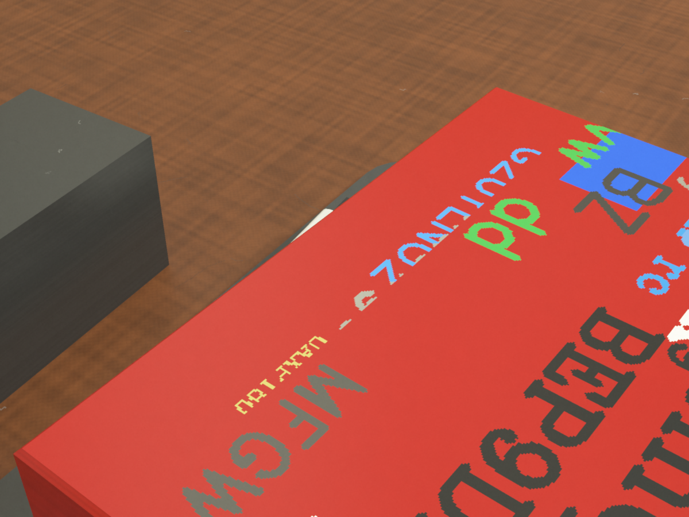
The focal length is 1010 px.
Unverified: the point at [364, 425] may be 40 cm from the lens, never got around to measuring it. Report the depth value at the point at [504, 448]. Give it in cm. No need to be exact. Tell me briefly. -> Roughly 11 cm.
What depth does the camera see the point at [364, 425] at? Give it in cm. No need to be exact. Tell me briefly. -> Depth: 11 cm.
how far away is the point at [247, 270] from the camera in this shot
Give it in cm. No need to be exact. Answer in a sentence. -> That's 27 cm.
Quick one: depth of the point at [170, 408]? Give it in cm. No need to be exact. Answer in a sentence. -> The camera is 12 cm from the point at [170, 408].
